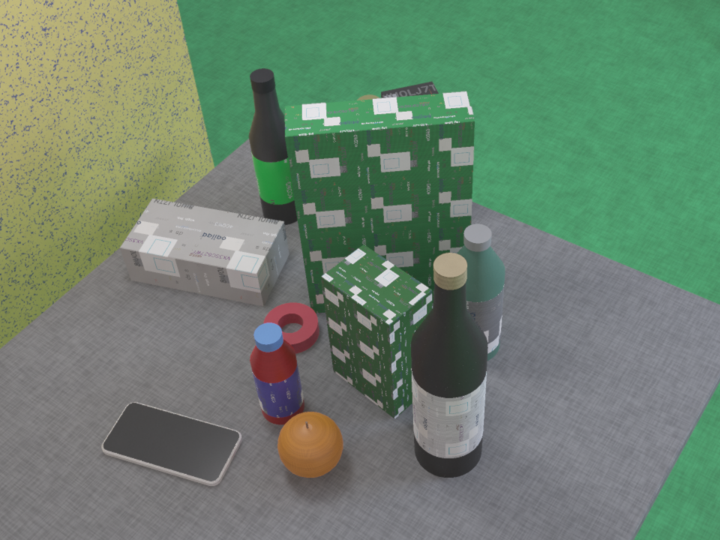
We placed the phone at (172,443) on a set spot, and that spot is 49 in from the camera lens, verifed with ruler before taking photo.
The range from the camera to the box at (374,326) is 45.2 in.
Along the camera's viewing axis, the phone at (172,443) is 49 in out.
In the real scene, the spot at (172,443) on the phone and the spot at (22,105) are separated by 24.3 in, point to point.
